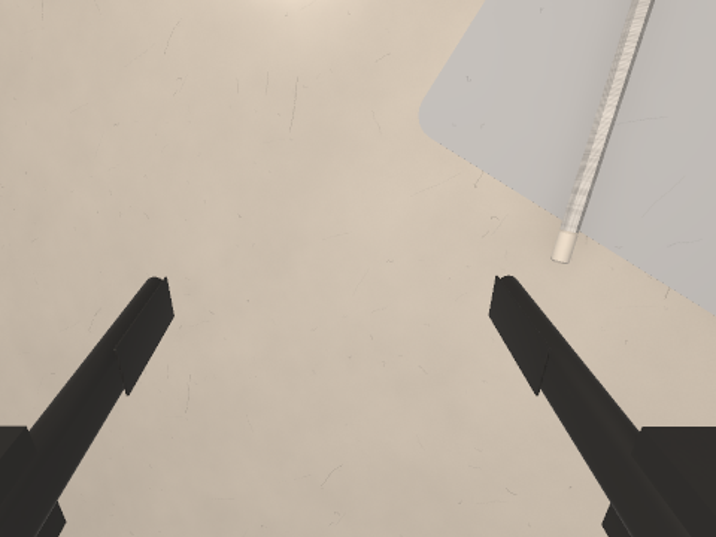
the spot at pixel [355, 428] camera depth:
10.1 inches
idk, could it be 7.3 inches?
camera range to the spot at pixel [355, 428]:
10.1 inches
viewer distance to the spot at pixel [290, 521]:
10.9 inches
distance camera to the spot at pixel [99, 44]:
10.5 inches
